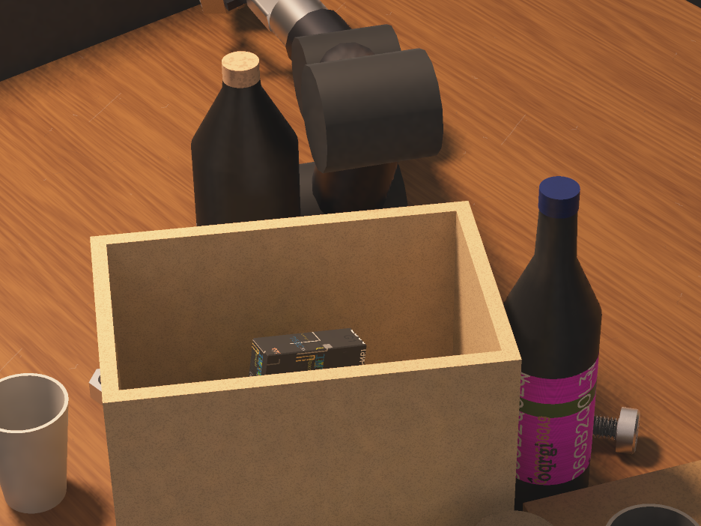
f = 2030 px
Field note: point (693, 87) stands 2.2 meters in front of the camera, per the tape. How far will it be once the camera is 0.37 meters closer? That comes to 1.83 meters.
